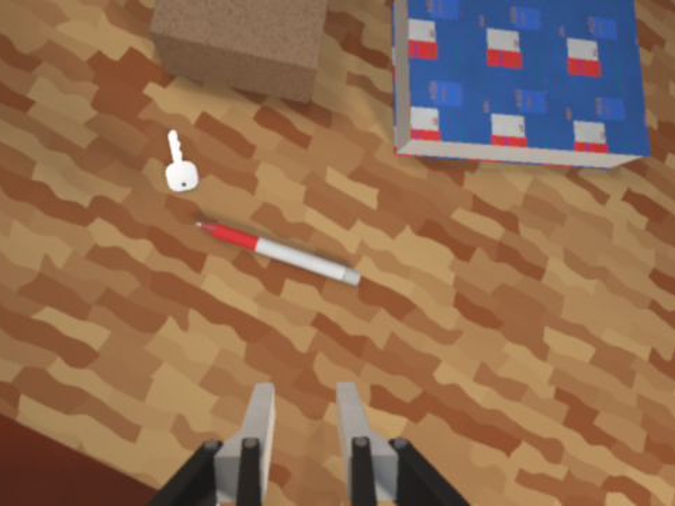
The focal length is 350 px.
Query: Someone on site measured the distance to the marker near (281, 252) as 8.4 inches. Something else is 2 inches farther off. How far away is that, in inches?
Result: 10.4 inches.
